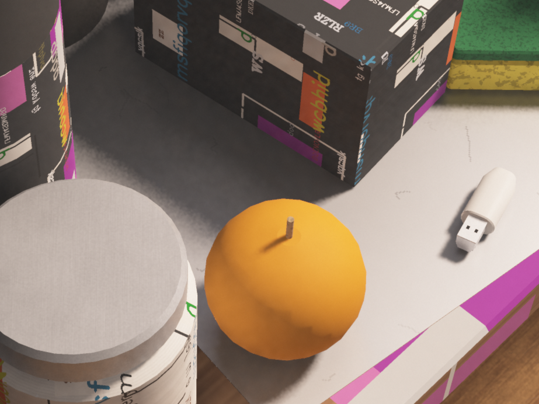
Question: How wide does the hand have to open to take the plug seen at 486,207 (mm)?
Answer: around 14 millimeters

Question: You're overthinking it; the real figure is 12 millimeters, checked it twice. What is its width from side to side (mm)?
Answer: 12 millimeters

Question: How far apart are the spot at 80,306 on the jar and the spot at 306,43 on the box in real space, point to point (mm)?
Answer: around 143 millimeters

